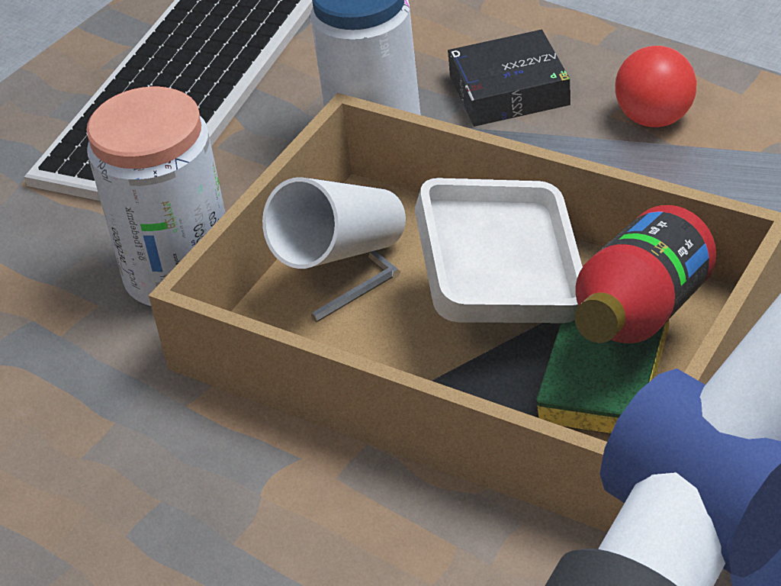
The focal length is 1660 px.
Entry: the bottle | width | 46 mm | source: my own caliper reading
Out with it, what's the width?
46 mm

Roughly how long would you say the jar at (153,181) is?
Approximately 95 mm

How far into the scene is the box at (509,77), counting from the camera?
Approximately 1018 mm

